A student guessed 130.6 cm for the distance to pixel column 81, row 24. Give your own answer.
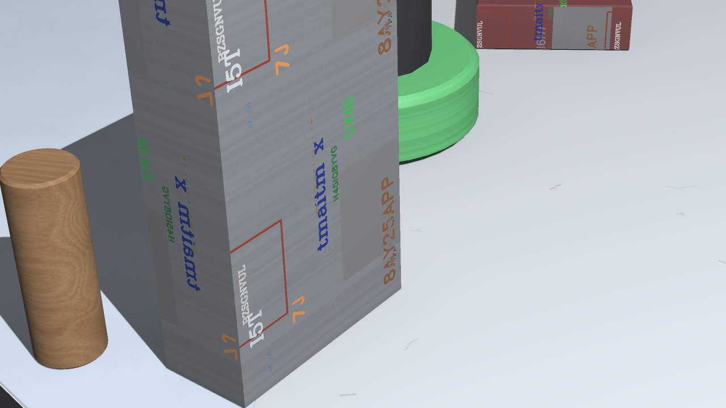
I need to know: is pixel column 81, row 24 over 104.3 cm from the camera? No.
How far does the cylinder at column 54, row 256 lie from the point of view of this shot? ~44.9 cm.
